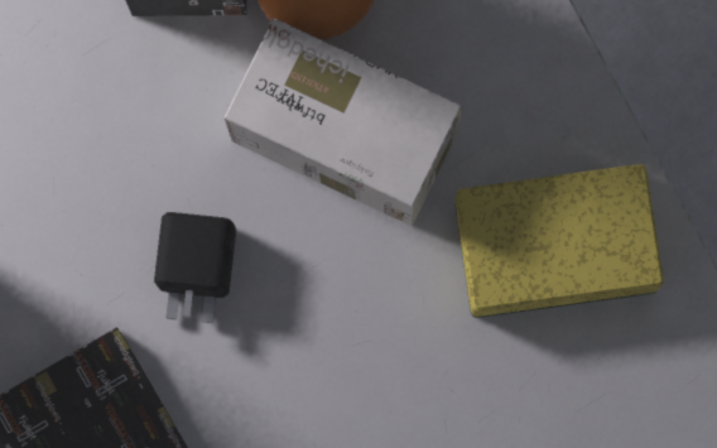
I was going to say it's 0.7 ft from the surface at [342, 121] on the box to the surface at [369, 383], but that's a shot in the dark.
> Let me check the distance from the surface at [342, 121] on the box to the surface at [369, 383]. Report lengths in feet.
0.5 ft
